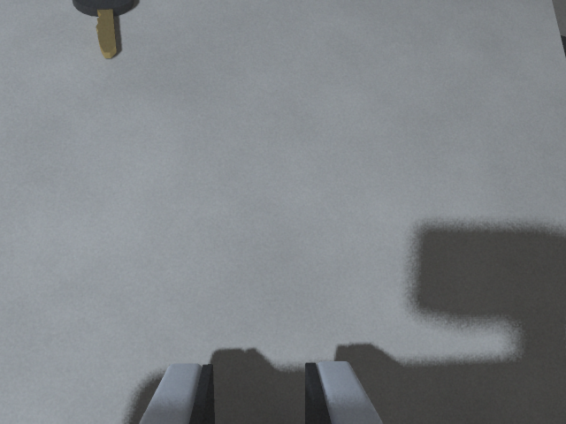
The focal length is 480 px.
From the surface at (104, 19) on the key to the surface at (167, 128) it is 52 millimeters.
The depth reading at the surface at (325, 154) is 163 millimeters.
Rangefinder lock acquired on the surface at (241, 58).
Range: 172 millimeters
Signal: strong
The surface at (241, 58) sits 172 millimeters from the camera.
